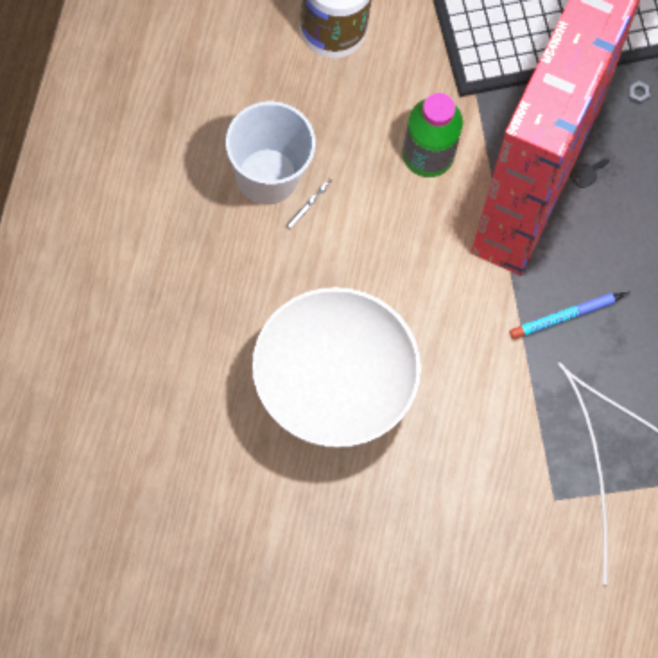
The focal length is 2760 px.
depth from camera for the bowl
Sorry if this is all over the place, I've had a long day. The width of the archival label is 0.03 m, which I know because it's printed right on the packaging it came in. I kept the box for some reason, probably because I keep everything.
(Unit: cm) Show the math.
True span: about 15.9 cm
Edge pixels: (253, 368), (418, 368)
Apparent span = 418 - 253 = 165 px
Distance = focal length * true span / apparent span = 2760 * 15.9 / 165 = 266.0 cm
